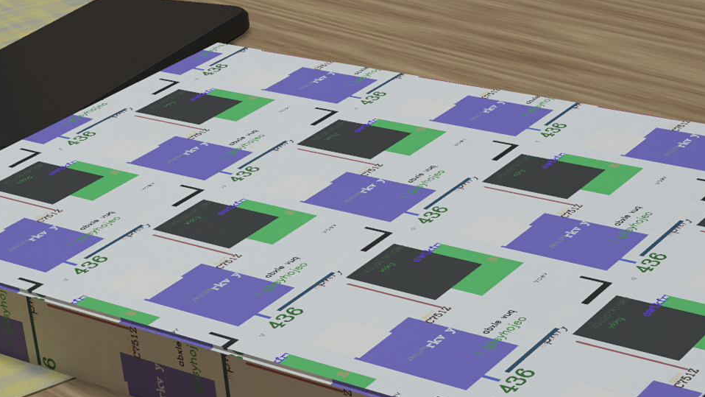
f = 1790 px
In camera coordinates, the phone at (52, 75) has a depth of 0.643m.
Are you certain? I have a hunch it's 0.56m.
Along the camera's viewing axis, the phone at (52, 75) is 0.643m out.
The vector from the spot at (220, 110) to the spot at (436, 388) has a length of 0.19m.
